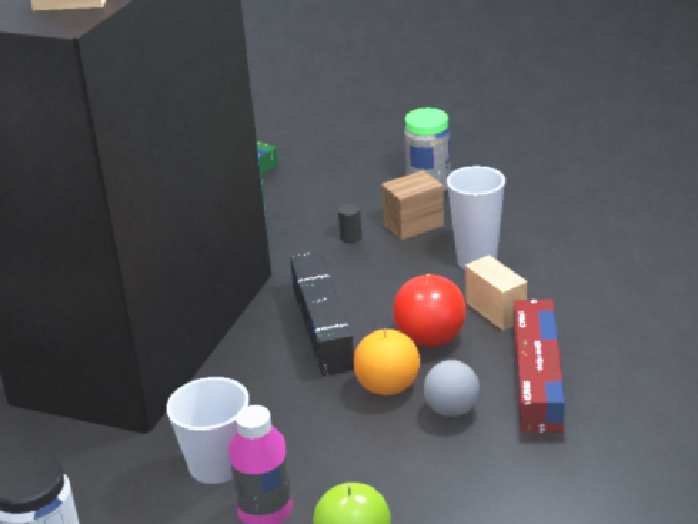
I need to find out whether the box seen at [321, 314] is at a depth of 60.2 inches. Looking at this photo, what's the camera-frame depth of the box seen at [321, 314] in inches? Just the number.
53.3
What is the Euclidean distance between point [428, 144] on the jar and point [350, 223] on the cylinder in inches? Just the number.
6.2
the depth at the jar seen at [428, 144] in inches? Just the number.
63.1
